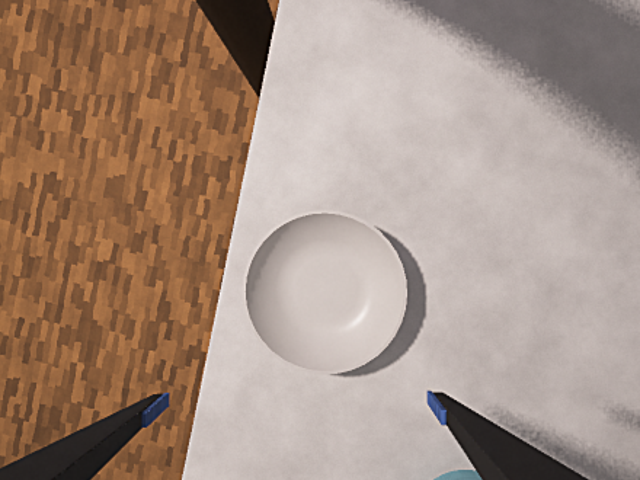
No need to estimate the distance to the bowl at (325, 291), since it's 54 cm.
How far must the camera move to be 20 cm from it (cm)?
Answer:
34 cm
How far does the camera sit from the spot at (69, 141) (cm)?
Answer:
~147.5 cm
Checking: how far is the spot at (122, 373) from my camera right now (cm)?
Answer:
~147.5 cm
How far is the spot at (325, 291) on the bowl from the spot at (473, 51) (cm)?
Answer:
~35.6 cm
